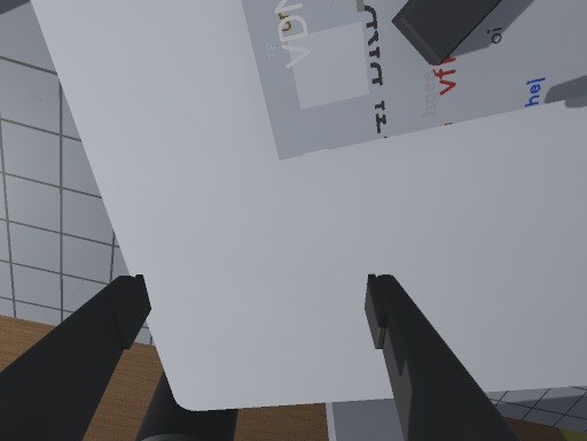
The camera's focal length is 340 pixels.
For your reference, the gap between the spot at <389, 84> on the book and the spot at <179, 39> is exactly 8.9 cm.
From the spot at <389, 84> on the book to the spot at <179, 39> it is 8.9 cm.
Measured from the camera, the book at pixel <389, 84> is 14.2 cm away.
